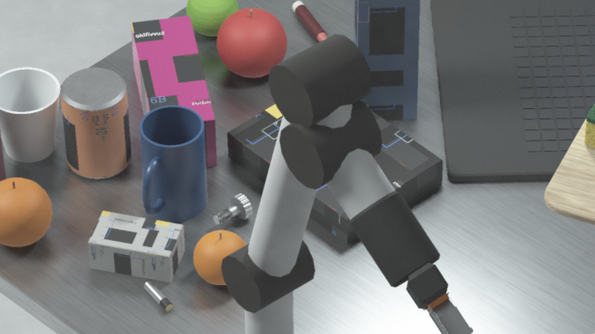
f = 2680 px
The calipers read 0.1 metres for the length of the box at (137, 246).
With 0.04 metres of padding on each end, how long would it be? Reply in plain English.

That would be 0.18 metres.

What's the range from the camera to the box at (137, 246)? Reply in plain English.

The depth is 2.84 metres.

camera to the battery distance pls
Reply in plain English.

It's 2.83 metres away.

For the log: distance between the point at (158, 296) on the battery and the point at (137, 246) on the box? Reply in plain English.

Straight line: 0.06 metres.

